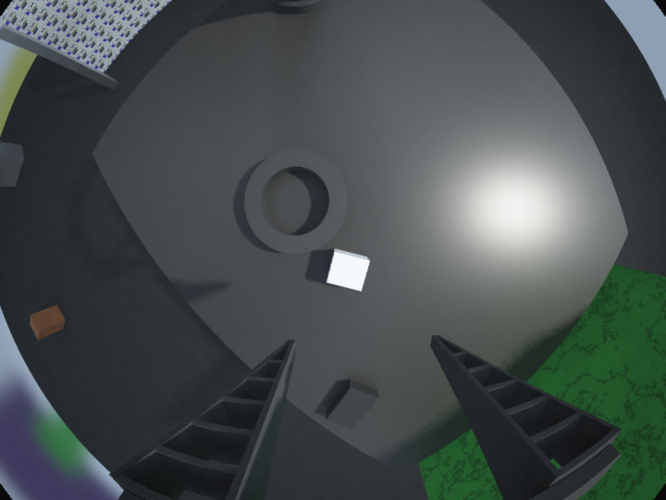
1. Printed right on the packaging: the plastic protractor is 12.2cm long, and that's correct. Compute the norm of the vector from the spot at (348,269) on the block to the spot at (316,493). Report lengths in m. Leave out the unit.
1.983
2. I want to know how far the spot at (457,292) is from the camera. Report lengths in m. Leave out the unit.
0.299
